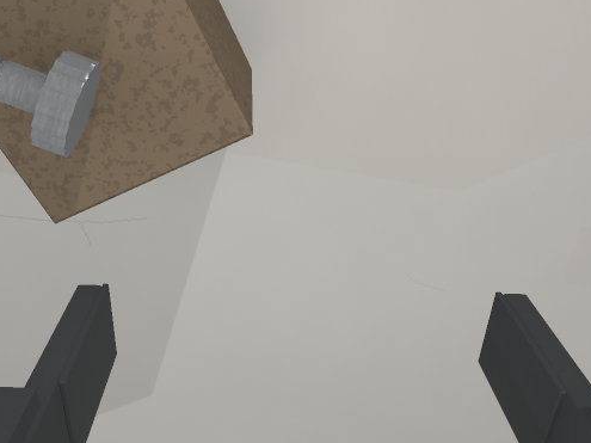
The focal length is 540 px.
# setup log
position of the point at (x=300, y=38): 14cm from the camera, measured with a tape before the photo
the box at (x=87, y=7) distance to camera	8.3cm
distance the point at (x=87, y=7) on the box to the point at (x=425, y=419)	18.7cm
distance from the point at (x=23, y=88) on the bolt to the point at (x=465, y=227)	13.4cm
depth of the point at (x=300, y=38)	14cm
